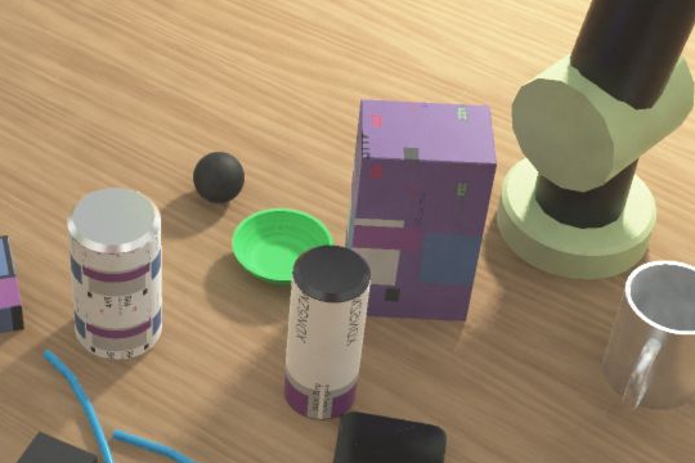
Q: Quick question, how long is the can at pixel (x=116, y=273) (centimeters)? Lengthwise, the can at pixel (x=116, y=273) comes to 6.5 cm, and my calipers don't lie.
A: 6.5 cm
